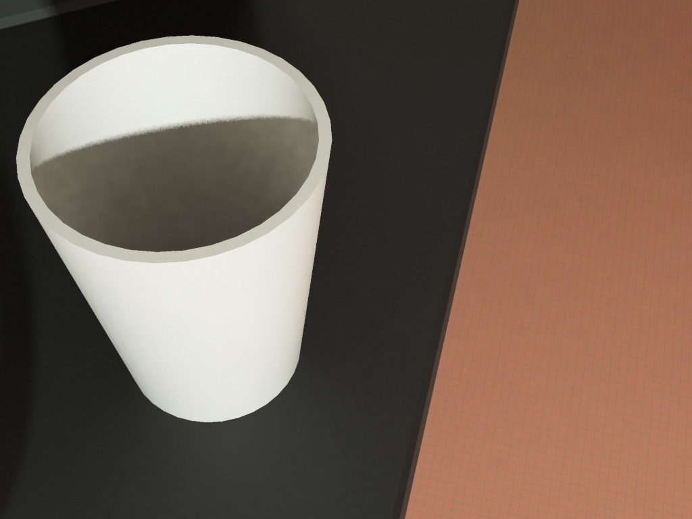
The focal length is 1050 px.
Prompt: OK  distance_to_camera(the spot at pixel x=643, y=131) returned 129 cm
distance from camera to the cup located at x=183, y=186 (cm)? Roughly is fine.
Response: 29

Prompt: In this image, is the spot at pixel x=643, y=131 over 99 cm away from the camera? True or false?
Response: true

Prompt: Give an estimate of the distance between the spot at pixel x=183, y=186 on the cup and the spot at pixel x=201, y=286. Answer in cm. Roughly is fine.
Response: 7

